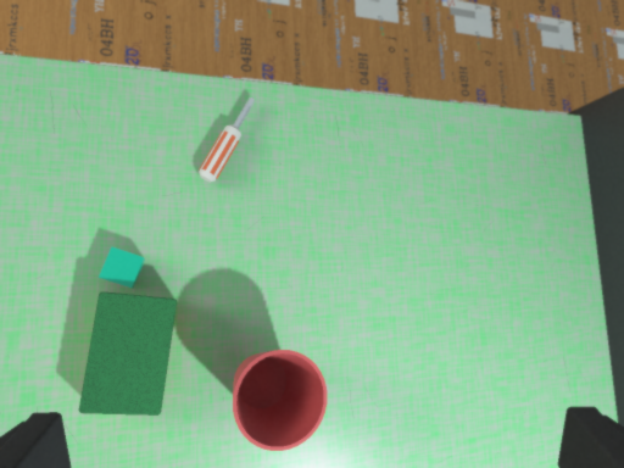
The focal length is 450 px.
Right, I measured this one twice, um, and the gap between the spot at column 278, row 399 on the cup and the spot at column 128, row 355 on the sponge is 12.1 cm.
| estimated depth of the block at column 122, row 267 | 32.4 cm |
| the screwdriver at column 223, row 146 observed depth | 36.2 cm |
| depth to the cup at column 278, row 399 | 35.8 cm |
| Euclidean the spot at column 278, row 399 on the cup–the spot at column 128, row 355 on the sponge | 12.1 cm |
